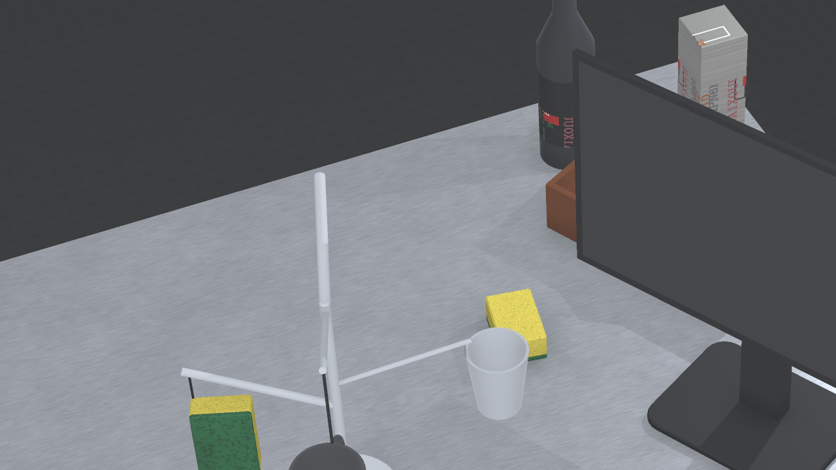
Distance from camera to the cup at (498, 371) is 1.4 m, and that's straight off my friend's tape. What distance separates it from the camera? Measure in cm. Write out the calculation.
Distance = 140.0 cm, as given
There's nothing to calculate: the depth is 140.0 cm.
